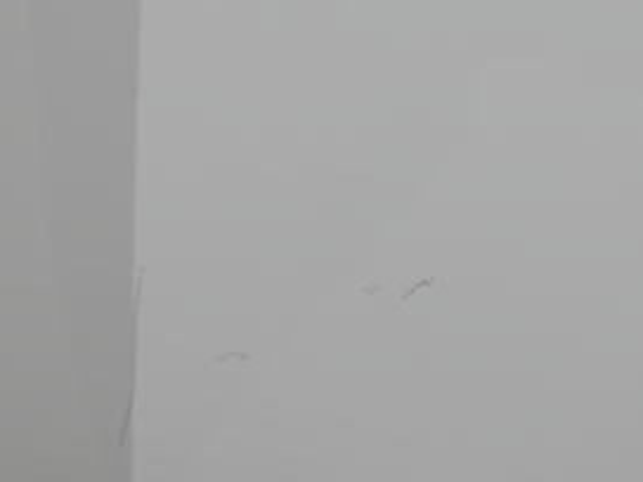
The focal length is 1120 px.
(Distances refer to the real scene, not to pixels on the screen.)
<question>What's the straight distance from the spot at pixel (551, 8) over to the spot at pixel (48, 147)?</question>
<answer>Straight line: 54 millimetres.</answer>
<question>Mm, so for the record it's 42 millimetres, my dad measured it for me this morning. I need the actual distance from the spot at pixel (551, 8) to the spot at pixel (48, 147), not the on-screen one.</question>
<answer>No need to estimate: it's 42 millimetres.</answer>
